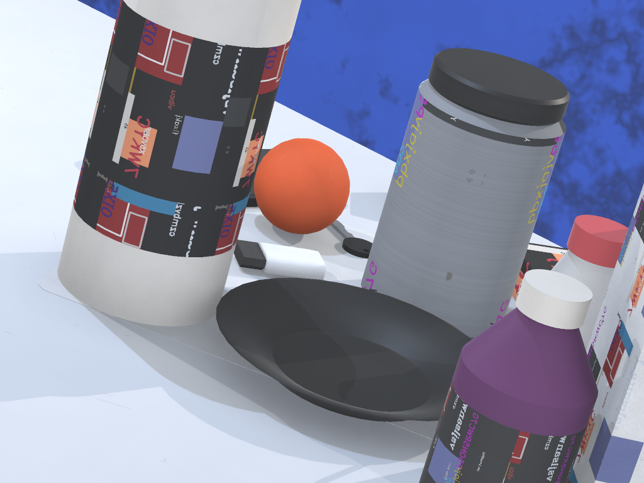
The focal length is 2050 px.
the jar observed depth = 1092 millimeters
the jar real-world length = 148 millimeters
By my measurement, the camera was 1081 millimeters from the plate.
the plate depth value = 1081 millimeters
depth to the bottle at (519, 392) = 856 millimeters
